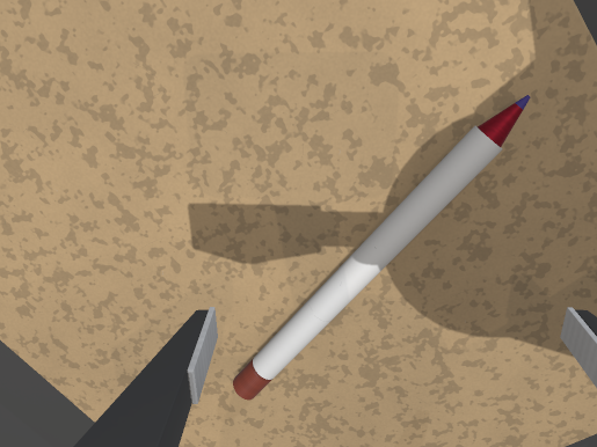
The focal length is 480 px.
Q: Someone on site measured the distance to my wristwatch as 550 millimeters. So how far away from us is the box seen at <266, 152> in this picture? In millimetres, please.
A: approximately 123 mm
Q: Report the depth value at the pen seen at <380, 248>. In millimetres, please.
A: approximately 123 mm
